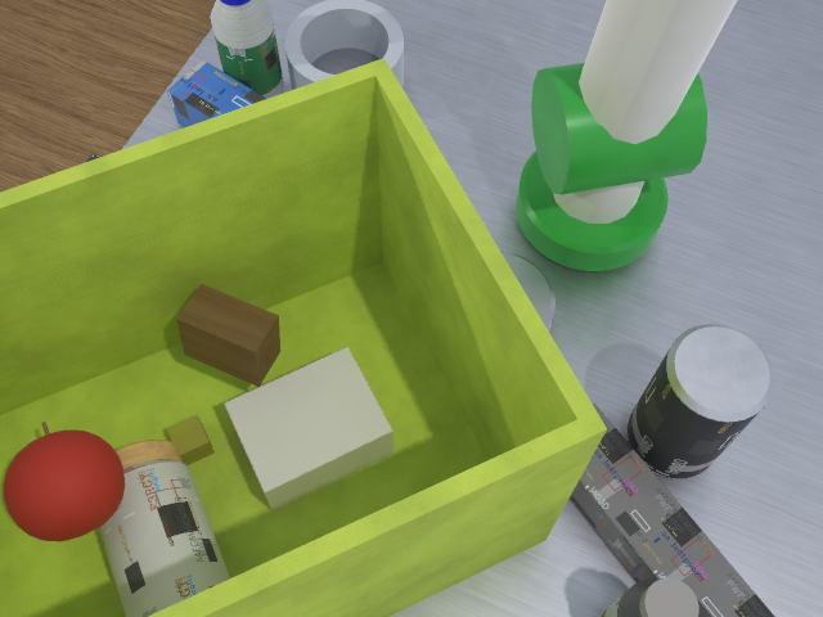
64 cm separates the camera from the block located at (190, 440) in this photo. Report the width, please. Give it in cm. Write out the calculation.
Distance ~ 64.0 cm (as stated)
Edges: (177, 446), (206, 433)
Apparent span = sqrt((206 - 177)**2 + (446 - 433)**2) = 32 px
Focal length ~ 920 px
Real span = distance * apparent span / focal length = 64.0 * 32 / 920 = 2.2 cm
